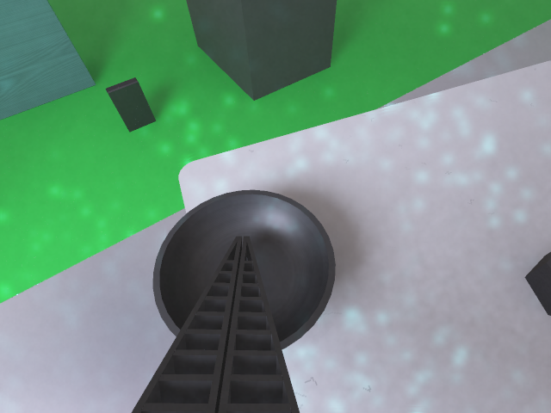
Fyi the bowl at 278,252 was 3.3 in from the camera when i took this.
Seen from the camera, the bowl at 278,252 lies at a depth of 3.3 in.
